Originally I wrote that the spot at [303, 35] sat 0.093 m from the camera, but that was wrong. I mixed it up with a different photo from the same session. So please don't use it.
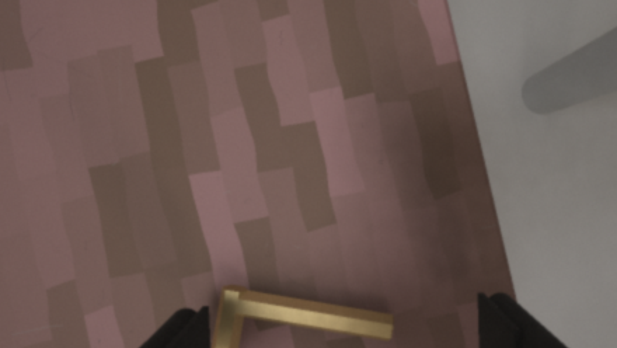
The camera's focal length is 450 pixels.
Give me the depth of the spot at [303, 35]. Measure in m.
0.167

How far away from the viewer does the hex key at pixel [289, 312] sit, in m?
0.159

